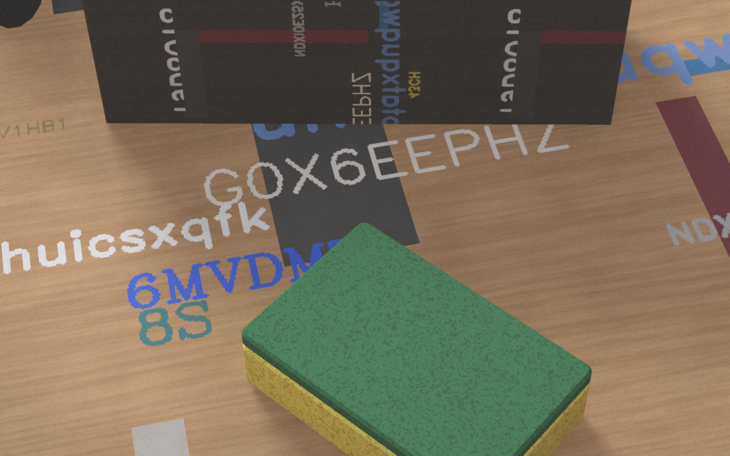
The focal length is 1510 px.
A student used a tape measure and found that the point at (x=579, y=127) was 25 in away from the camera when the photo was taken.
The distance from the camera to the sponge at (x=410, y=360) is 21 in.
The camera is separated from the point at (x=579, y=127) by 25 in.
